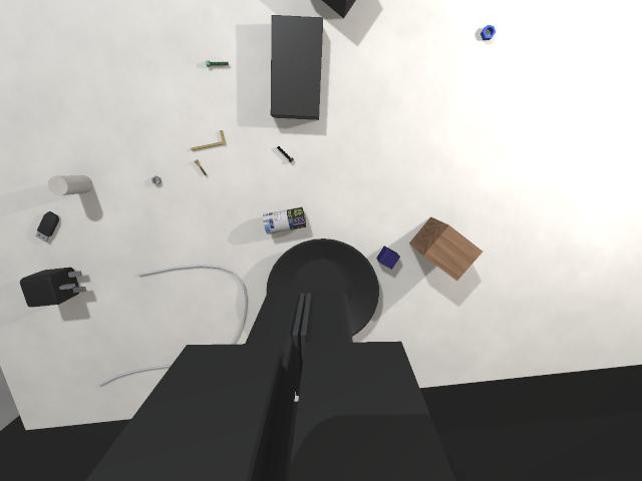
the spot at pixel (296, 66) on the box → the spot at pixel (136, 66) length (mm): 191
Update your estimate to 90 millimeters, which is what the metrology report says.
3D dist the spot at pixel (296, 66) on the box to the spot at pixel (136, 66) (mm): 90
